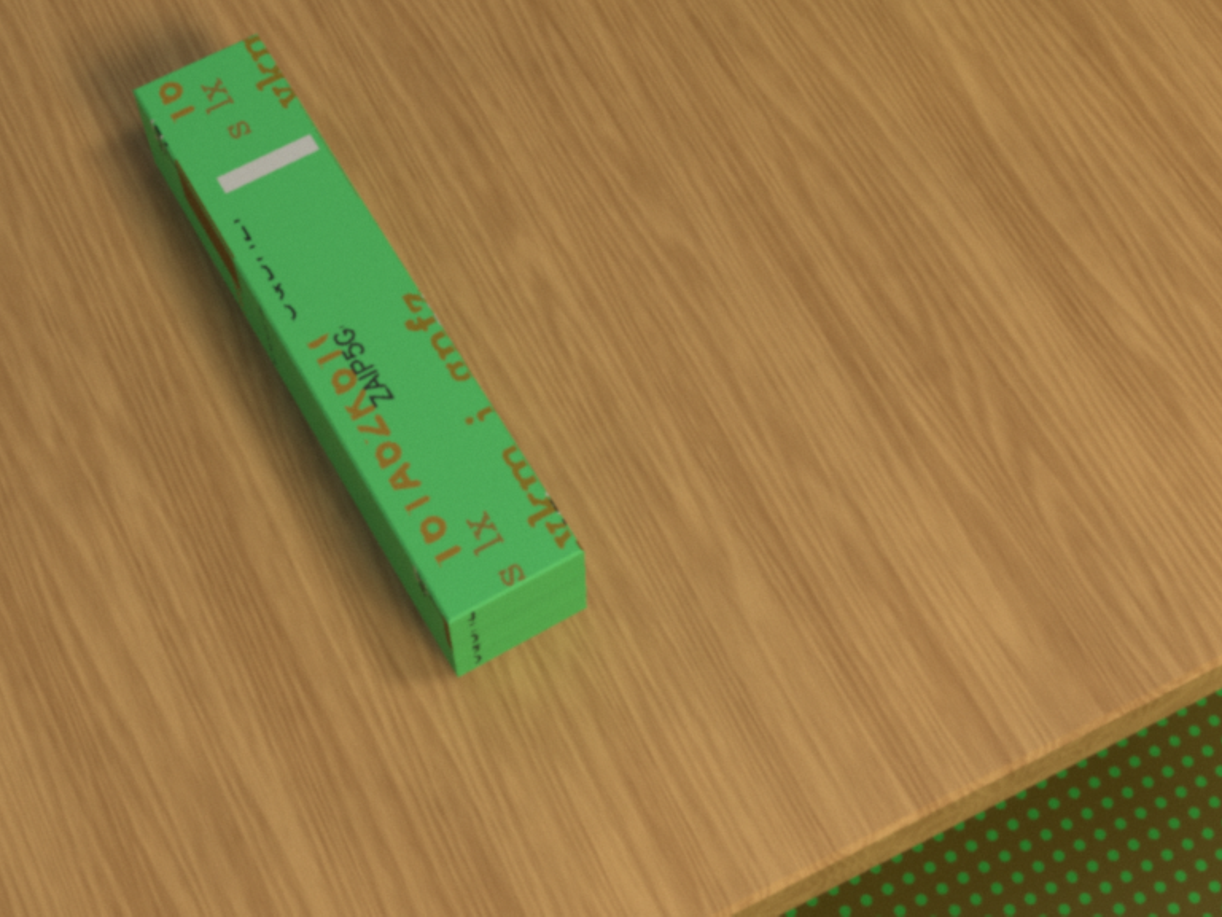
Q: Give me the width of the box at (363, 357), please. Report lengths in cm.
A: I'd estimate 4.6 cm.
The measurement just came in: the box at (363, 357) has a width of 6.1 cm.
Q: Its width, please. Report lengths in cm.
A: According to the information above, 6.1 cm.
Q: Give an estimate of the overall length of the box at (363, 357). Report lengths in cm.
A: It's 26.5 cm long.
